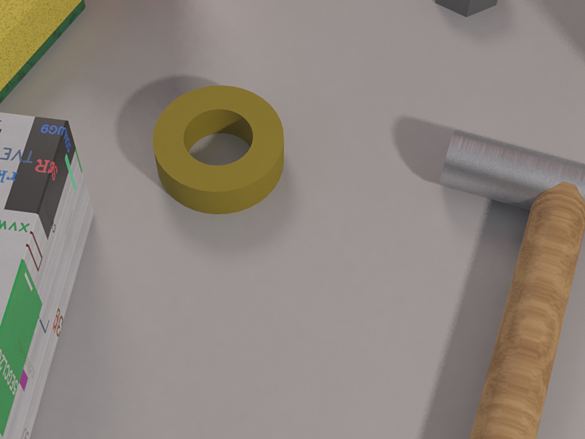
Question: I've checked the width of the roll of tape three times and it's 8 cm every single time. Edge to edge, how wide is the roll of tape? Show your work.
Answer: Actual size = 8.0 cm (given)
Answer: 8.0 cm
